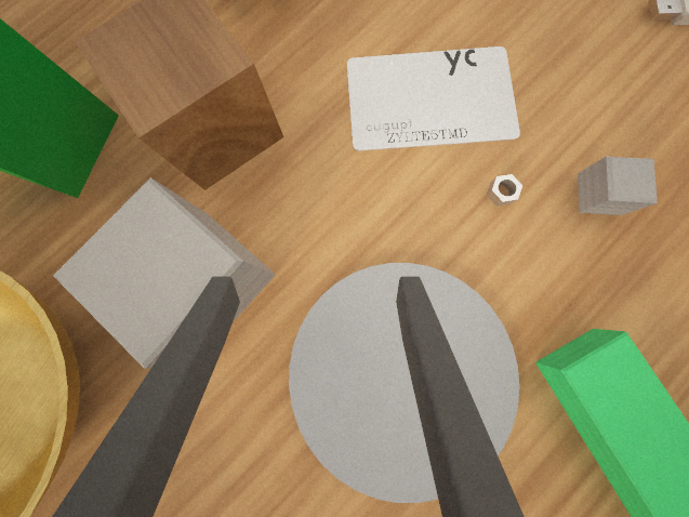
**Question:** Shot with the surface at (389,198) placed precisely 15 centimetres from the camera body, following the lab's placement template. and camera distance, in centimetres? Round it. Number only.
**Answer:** 15

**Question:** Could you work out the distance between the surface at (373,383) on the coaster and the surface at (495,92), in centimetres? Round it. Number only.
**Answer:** 16

